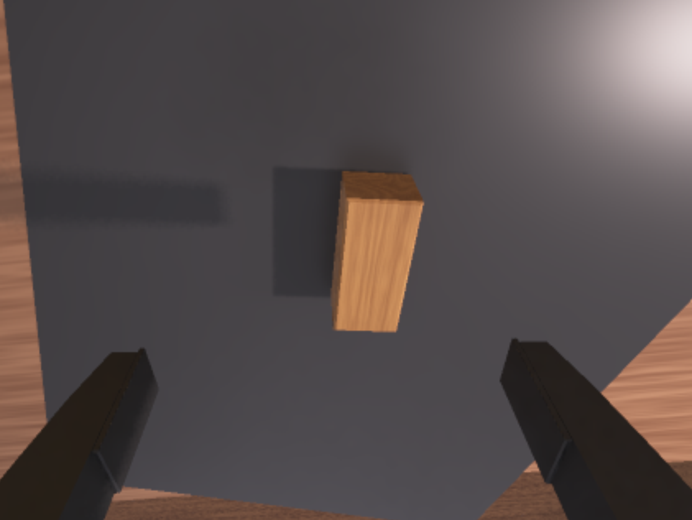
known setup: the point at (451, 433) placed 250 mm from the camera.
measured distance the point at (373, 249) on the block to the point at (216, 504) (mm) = 1955
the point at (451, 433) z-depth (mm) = 250
